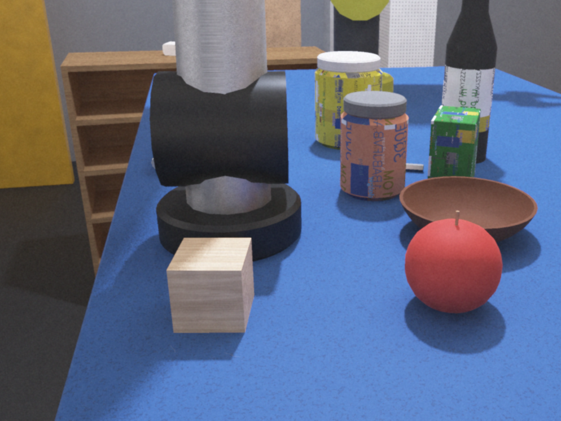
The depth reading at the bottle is 689 mm.
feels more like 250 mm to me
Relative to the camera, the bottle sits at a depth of 689 mm.
